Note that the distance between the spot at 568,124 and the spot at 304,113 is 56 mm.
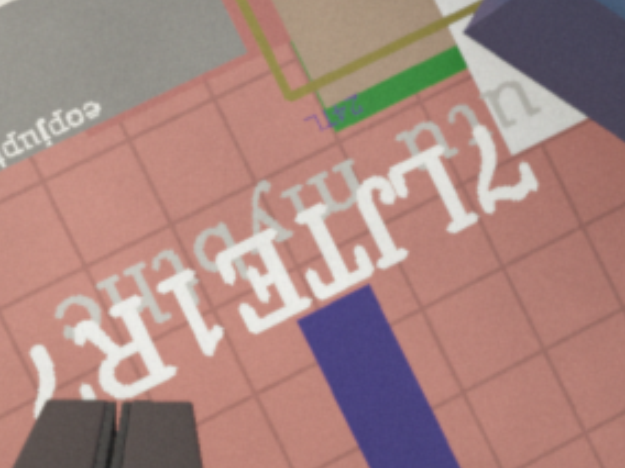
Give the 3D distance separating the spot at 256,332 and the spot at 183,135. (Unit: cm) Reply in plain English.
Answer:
Straight line: 4.3 cm.
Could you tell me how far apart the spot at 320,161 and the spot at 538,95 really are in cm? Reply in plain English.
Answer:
It comes to 4.8 cm.
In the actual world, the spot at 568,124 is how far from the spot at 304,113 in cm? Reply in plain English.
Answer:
The answer is 5.6 cm.
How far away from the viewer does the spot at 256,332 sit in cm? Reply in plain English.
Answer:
21 cm from the camera.
